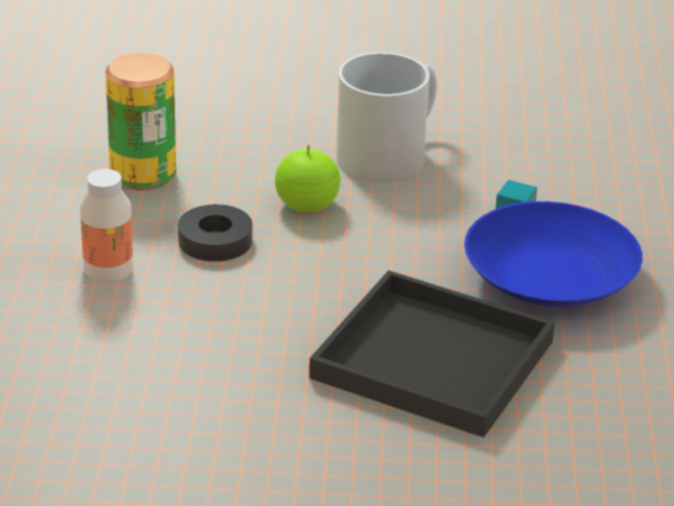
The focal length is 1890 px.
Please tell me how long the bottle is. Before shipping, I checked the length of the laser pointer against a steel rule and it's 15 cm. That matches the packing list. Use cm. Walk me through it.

Depth ≈ 171.8 cm
Opposite edges: (103, 169), (108, 280)
Span in the image = √((108 - 103)² + (280 - 169)²) = 111 px
Physical span = depth × span in the image / focal length = 171.8 × 111 / 1890 = 10.1 cm
